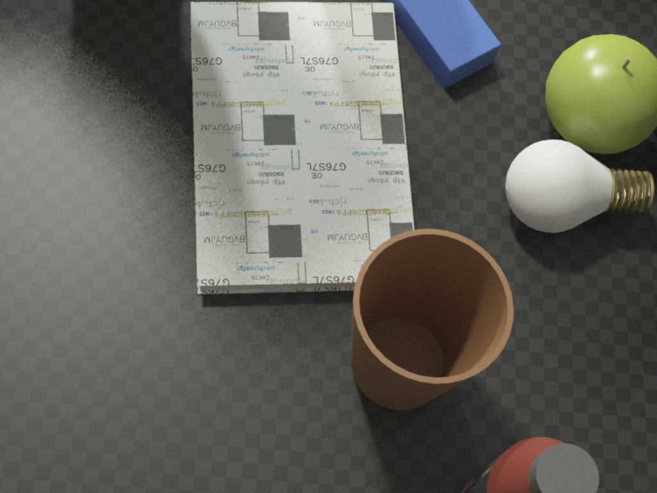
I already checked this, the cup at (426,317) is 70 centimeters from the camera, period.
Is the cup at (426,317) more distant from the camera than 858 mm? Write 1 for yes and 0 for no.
0

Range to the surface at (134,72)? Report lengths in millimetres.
~754 mm

